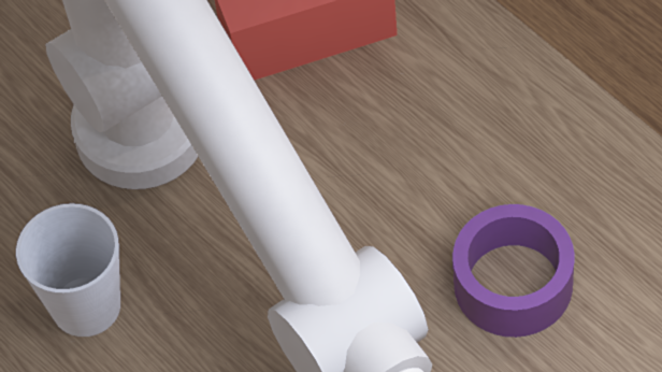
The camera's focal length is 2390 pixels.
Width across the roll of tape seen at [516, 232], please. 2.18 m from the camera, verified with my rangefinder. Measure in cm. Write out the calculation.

Distance from the camera = 218.0 cm (from the question)
Opposite edges: (454, 270), (573, 270)
Apparent span = 573 - 454 = 119 px
Physical span = distance from the camera * apparent span / focal length = 218.0 * 119 / 2390 = 10.9 cm
